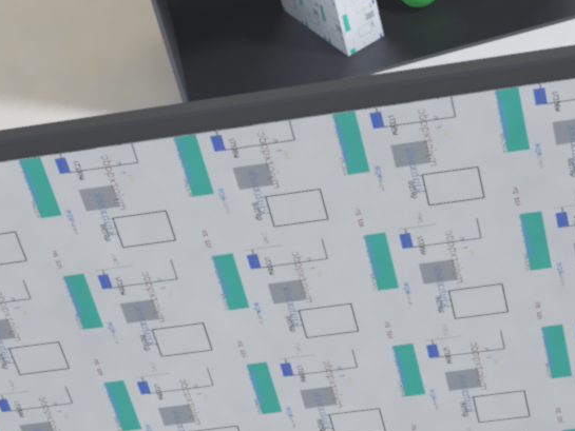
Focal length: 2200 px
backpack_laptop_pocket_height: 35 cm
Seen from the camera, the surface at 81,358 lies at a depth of 85.3 cm.
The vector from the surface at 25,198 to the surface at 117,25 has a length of 221.2 cm.
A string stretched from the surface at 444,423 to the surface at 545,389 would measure 4.3 cm.
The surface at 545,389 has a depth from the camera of 85.3 cm.
